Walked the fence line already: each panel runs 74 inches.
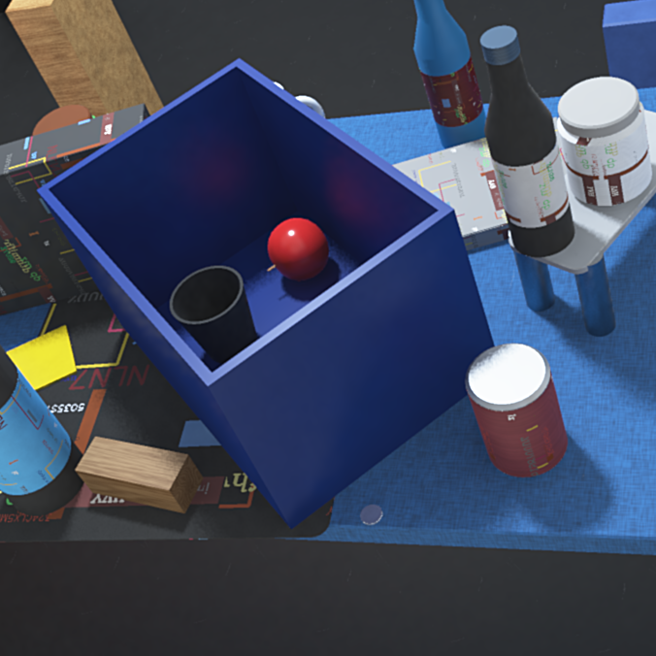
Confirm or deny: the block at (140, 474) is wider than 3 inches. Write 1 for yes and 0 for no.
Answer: 0
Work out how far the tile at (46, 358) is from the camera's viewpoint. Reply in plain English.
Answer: Its depth is about 54 inches.
